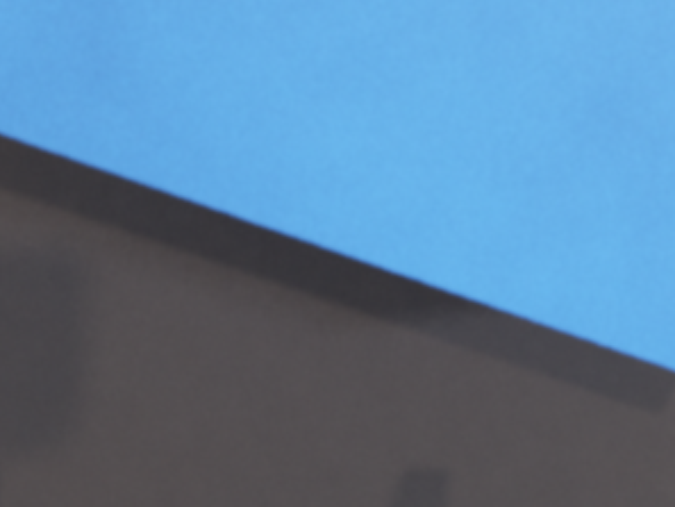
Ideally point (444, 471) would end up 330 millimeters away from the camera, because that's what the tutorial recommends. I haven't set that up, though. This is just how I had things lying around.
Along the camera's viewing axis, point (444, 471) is 223 millimeters out.
